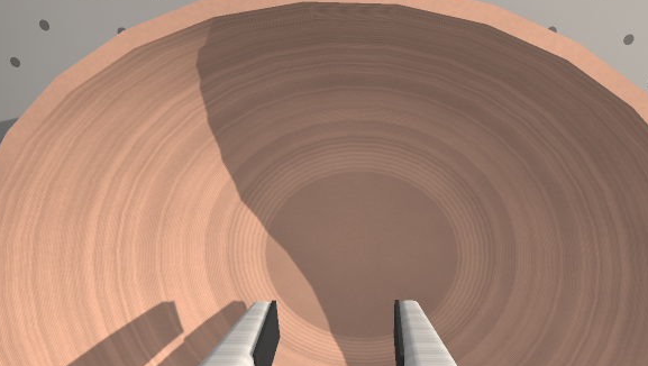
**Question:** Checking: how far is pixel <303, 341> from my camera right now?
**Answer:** 0.172 metres.

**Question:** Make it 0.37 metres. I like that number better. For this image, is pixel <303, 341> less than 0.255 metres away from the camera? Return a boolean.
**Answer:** True

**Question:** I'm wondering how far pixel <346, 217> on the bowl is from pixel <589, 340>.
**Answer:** 0.09 metres.

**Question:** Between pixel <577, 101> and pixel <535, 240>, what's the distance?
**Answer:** 0.064 metres.

